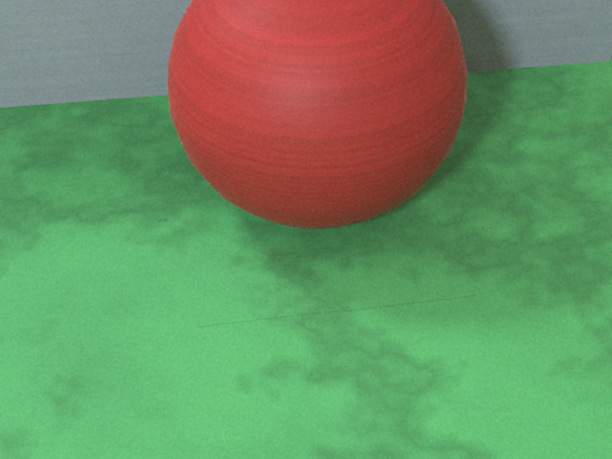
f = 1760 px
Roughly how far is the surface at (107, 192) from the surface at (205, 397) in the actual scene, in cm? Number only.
7.9
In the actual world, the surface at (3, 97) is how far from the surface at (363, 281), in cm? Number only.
12
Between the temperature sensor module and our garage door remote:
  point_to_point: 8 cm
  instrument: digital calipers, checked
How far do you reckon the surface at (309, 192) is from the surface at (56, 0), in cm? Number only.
10
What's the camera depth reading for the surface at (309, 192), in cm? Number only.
39.8
